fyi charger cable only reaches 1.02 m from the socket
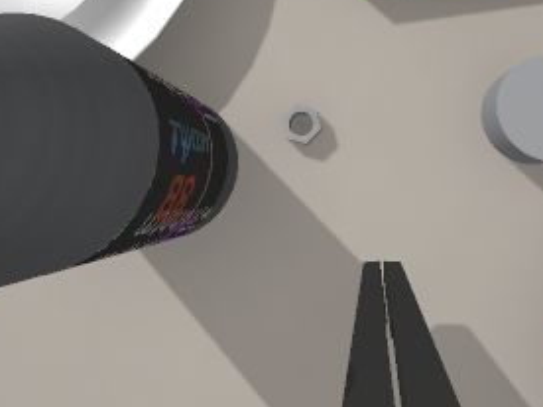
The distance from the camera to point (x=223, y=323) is 0.18 m.
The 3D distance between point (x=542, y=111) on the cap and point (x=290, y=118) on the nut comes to 0.09 m.
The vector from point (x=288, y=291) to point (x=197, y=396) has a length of 0.04 m.
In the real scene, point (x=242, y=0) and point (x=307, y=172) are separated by 0.07 m, point to point.
